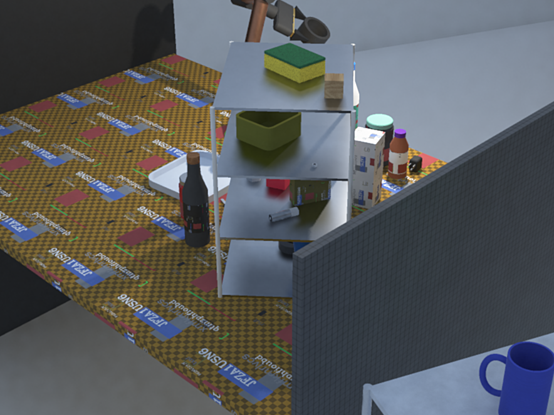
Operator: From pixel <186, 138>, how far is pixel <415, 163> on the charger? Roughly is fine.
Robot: 67 cm
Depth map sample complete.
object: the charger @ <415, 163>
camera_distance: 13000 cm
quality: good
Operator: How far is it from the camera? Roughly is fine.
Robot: Roughly 249 cm. The 13000 cm figure must have the wrong number or unit.
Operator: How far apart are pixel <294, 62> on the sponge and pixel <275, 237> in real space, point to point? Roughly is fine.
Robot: 36 cm
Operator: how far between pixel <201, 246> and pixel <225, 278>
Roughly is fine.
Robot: 15 cm
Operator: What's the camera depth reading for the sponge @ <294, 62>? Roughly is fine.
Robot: 189 cm
